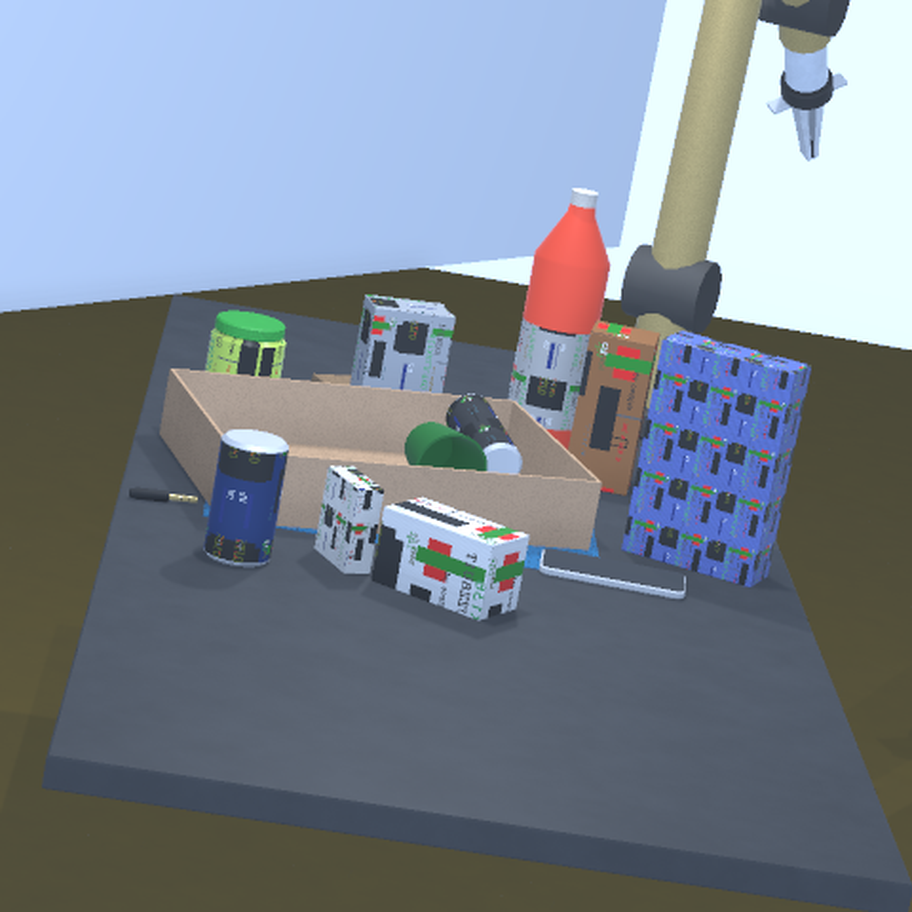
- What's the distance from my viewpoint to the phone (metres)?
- 3.38m
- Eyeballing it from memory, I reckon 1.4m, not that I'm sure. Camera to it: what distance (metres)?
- 3.38m
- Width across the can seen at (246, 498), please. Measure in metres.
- 0.06m
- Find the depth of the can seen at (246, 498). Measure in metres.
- 3.17m
